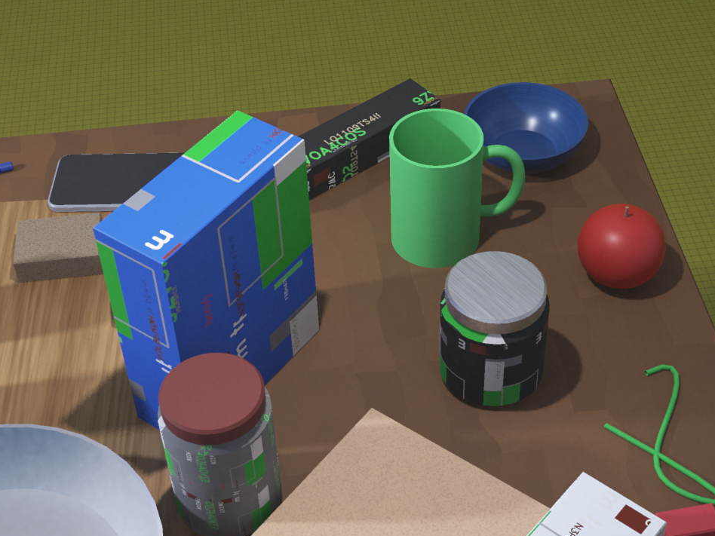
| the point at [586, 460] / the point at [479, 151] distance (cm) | 26 |
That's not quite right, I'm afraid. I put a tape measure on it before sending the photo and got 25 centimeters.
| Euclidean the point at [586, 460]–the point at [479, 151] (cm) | 25 |
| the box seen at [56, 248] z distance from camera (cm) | 108 |
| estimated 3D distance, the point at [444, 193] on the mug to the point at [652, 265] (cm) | 17 |
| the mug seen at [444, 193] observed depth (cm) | 102 |
